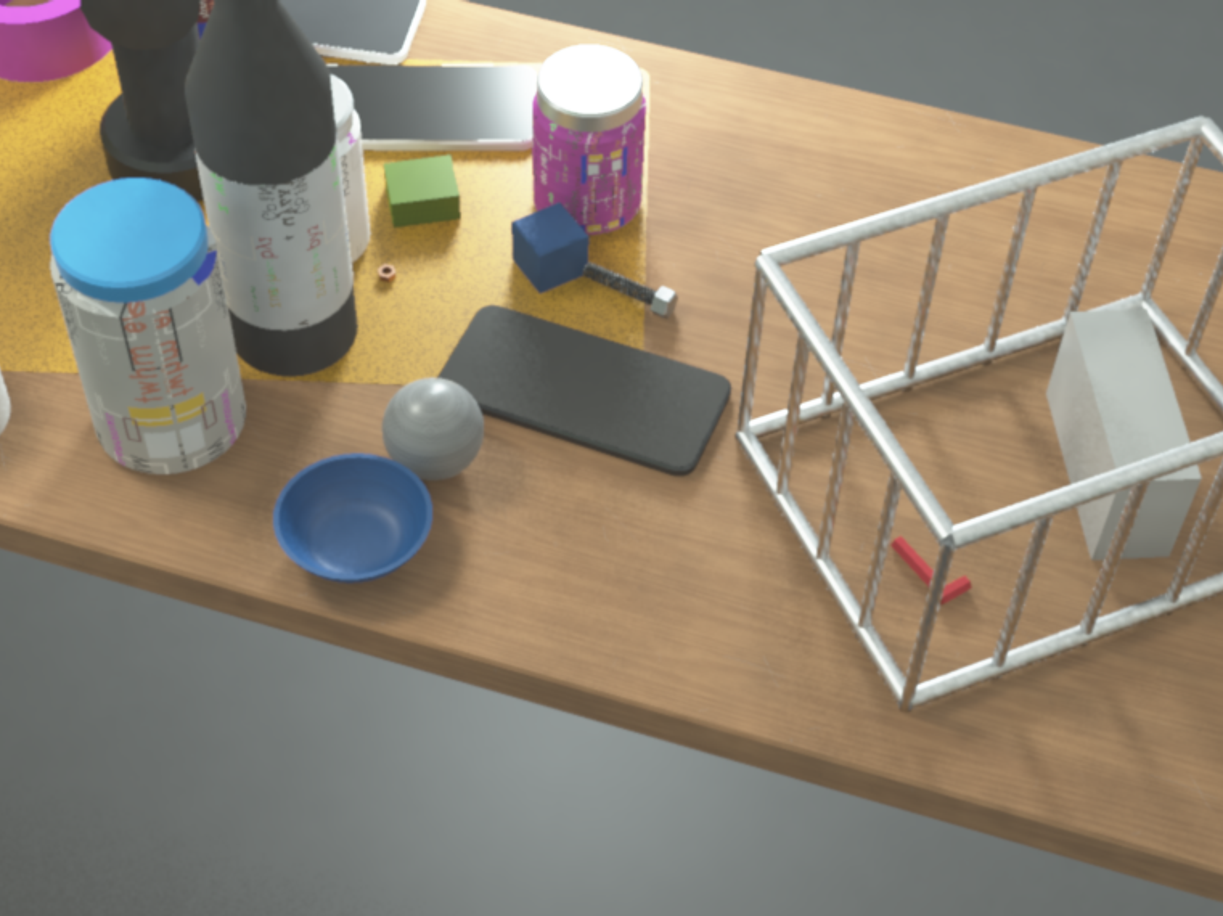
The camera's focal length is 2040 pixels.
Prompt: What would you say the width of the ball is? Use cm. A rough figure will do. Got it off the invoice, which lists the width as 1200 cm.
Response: I think there's been a mix-up: it looks like 5 cm, not 1200 cm.

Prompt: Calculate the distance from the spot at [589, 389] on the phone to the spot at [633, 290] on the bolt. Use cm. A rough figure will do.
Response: 8 cm

